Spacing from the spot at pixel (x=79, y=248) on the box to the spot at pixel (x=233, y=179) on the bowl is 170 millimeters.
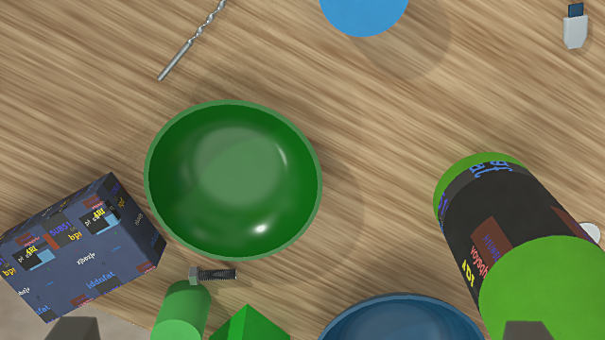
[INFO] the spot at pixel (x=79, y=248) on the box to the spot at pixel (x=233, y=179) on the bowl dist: 170 millimeters
